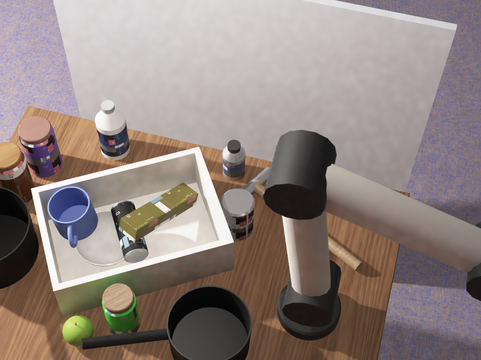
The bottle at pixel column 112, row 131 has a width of 7 centimeters.
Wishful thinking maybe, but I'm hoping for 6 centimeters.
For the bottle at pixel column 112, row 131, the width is 7 centimeters.
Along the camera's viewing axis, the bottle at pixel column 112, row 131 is 191 centimeters out.
